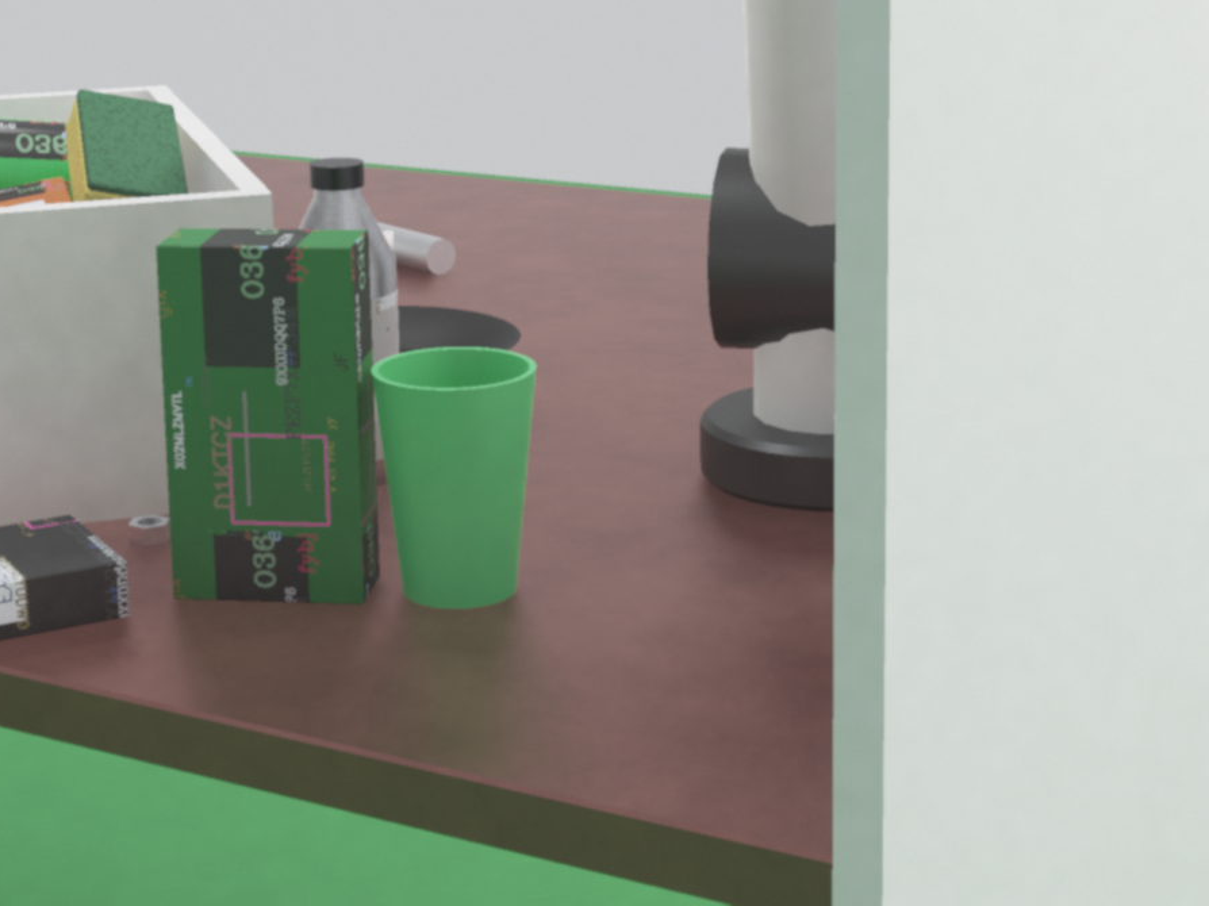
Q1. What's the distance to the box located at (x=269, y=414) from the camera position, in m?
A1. Roughly 1.25 metres.

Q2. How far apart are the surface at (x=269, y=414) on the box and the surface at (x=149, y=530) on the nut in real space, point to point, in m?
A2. Close to 0.14 metres.

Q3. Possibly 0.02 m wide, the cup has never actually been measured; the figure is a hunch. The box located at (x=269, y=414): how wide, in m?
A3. I'd estimate 0.1 metres.

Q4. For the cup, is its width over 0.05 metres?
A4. Yes.

